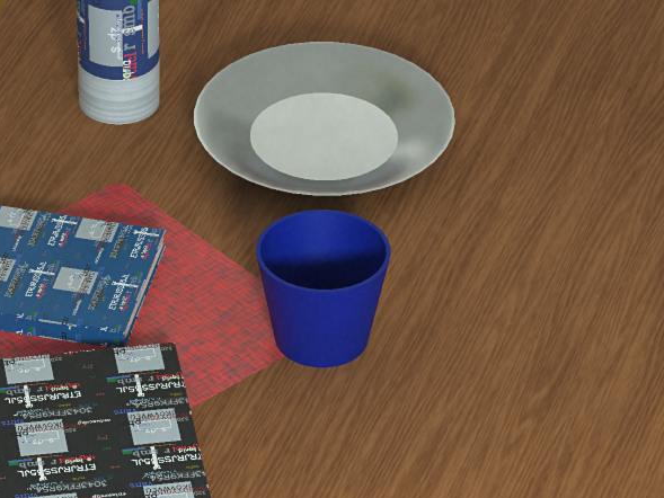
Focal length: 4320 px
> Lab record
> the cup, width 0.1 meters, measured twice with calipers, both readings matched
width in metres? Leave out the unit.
0.1

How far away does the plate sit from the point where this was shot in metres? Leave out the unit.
3.79

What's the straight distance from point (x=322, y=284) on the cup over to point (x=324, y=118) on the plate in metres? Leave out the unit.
0.26

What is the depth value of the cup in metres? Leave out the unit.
3.57

